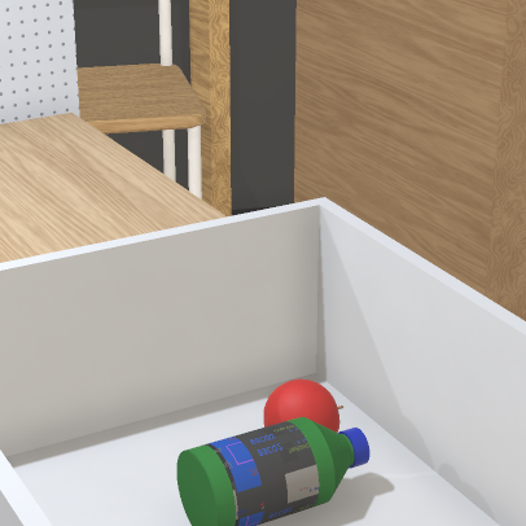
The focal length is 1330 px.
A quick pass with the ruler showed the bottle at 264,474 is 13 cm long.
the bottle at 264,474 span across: 5.8 cm.
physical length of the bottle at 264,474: 13 cm.
